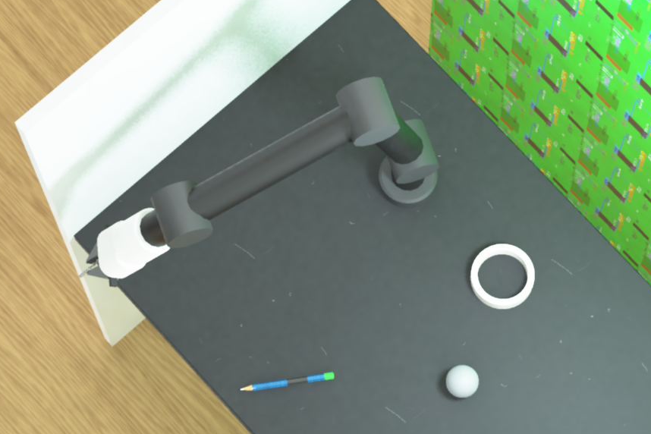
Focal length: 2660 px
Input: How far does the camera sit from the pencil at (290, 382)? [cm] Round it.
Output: 391 cm
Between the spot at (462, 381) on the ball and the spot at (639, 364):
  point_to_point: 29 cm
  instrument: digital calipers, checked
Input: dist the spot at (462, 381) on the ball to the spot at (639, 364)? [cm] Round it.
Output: 29 cm
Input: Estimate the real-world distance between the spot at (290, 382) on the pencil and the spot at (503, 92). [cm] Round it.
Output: 93 cm
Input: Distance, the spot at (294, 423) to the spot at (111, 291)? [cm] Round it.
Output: 65 cm
